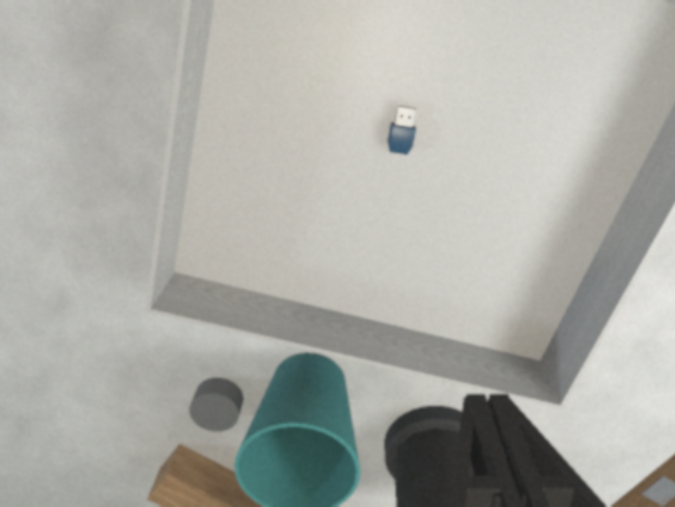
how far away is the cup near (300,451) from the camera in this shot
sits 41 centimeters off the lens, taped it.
41 centimeters.
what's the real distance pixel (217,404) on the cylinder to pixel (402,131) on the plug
24.4 centimeters.
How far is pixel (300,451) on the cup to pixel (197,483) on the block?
9.9 centimeters.
